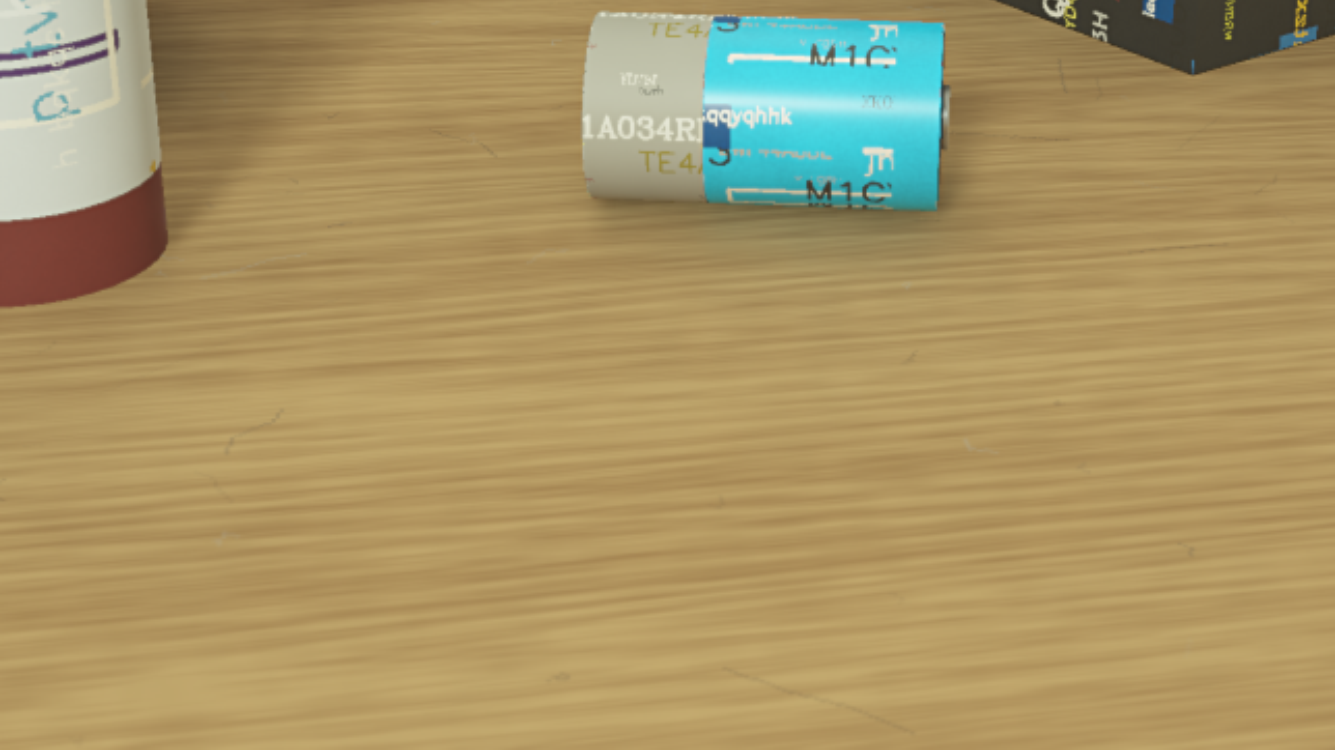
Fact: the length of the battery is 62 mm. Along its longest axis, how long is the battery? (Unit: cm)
6.2 cm
